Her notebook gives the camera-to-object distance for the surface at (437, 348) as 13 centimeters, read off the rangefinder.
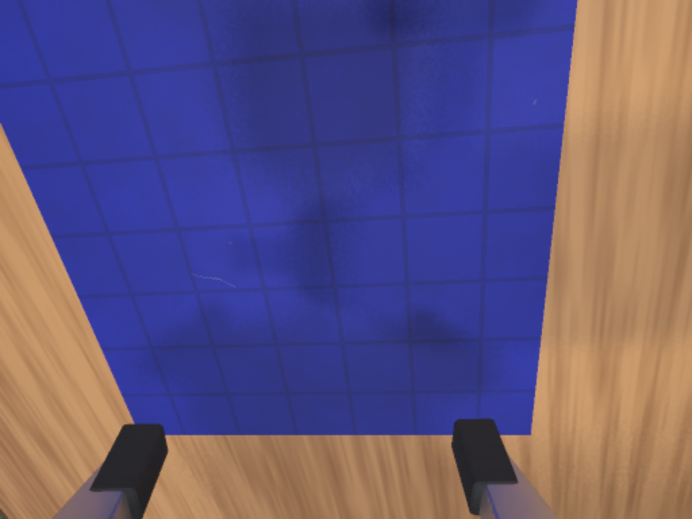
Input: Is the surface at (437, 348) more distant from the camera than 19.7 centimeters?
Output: nope
